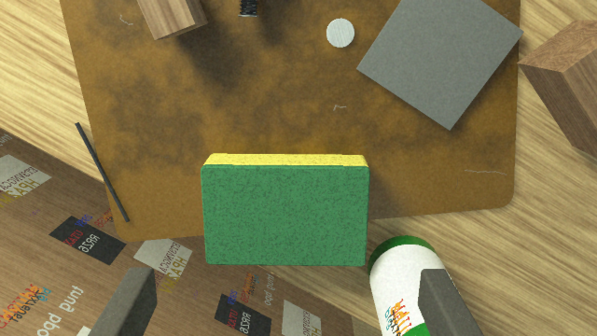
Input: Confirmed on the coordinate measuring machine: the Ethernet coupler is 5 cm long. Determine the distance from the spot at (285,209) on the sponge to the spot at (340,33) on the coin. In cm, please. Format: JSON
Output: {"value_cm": 12}
